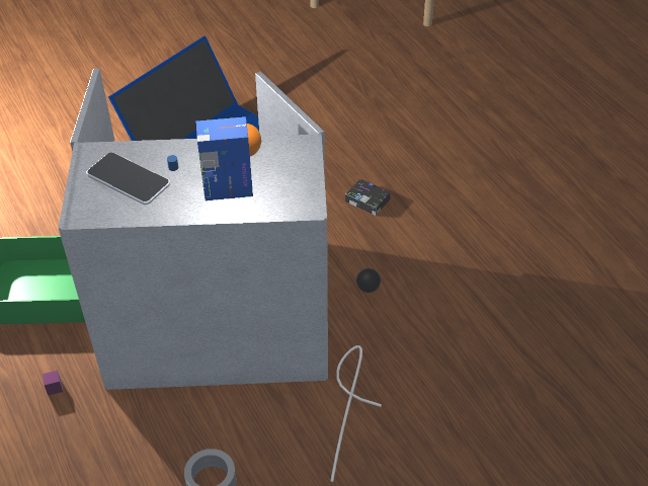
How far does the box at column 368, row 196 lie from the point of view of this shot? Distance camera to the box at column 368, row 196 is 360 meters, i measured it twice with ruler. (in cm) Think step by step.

360 meters can't be right, so I'll go by the picture.
Actual span ≈ 10.1 cm
Opposite edges: (351, 189), (384, 204)
Apparent span = sqrt((384 - 351)^2 + (204 - 189)^2) = 36 px
Focal length ≈ 1000 px
Depth = focal length * actual span / apparent span = 1000 * 10.1 / 36 = 280.6 cm
